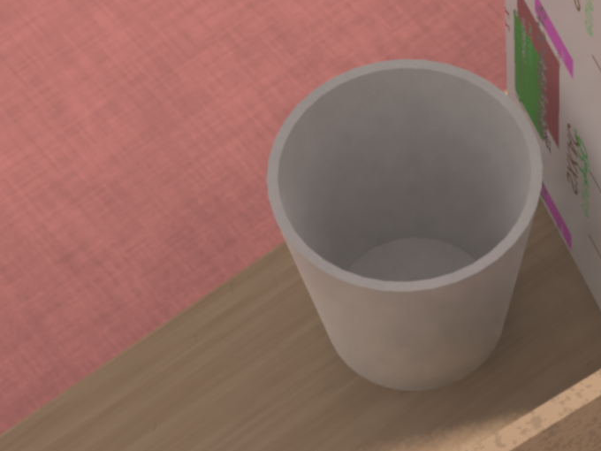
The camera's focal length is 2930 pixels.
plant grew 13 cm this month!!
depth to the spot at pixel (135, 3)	206.4 cm
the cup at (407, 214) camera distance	86.4 cm
